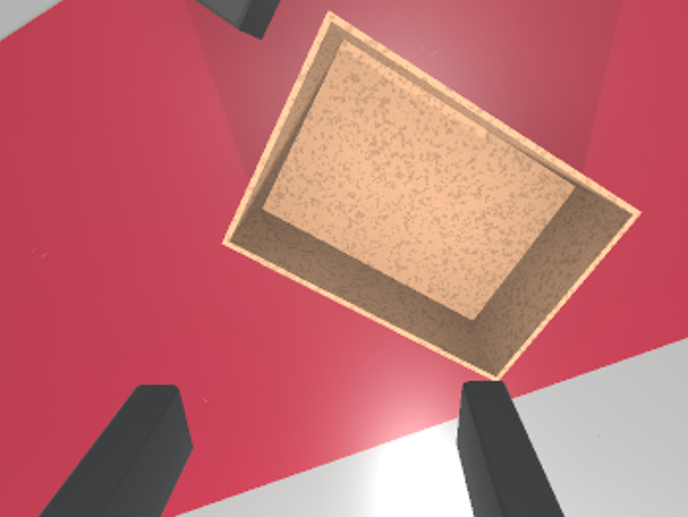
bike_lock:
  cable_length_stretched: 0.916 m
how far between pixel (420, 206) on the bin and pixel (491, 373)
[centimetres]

8.7 centimetres

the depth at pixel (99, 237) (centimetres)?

23.1 centimetres

